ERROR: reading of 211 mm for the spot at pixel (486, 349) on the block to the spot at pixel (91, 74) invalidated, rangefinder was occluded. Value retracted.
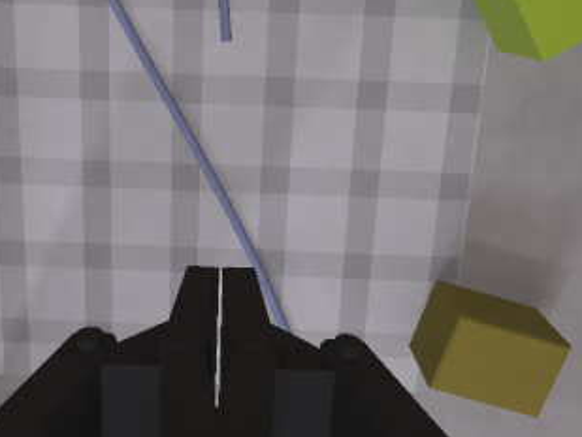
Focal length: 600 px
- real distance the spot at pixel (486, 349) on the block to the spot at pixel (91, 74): 262 mm
